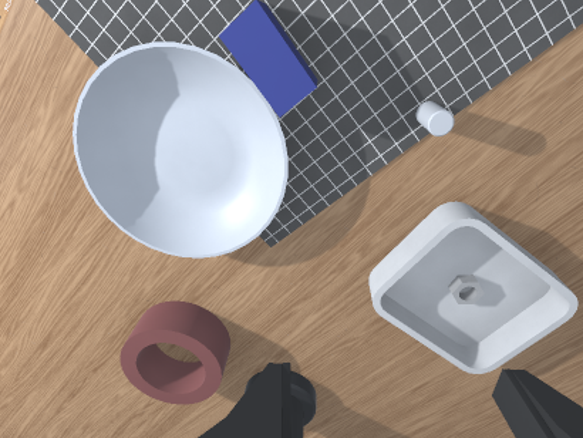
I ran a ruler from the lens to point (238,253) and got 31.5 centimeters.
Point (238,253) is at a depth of 31.5 centimeters.
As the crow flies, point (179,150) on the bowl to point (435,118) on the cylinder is 16.8 centimeters.
